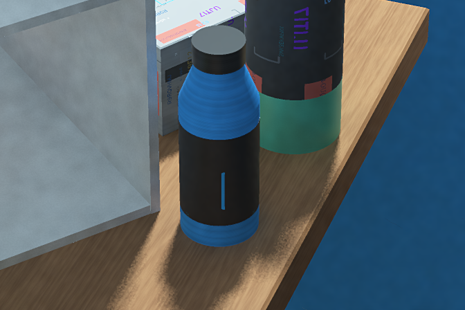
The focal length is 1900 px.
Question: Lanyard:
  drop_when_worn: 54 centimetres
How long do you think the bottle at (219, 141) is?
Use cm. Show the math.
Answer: Distance ≈ 106.5 cm
Edge pixels: (219, 25), (219, 246)
Size in the image = 246 - 25 = 221 px
Real size = distance * size in the image / focal length = 106.5 * 221 / 1900 = 12.4 cm
